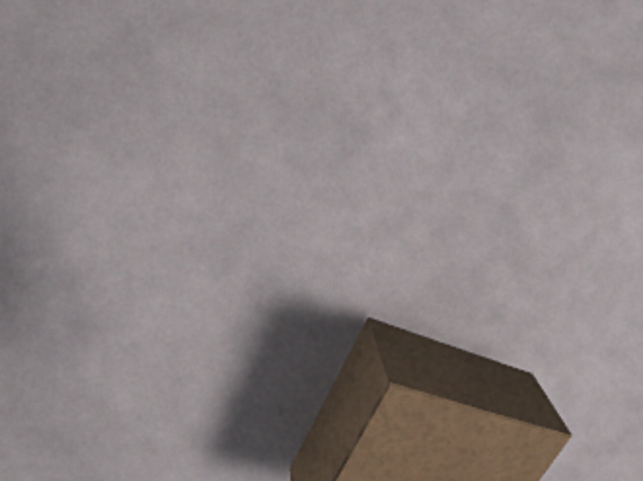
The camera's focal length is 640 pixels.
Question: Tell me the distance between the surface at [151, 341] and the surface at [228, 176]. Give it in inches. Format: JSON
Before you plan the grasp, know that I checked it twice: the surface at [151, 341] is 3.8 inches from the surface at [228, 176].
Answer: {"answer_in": 3.8}

